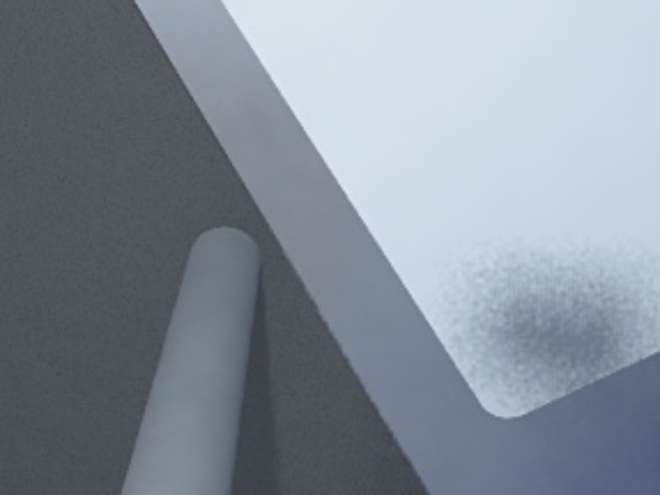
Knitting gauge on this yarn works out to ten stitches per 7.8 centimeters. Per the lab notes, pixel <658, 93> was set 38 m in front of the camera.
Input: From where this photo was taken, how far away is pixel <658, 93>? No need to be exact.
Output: 38 m can't be right. It looks like about 38 centimeters.
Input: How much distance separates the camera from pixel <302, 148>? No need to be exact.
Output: approximately 39 centimeters
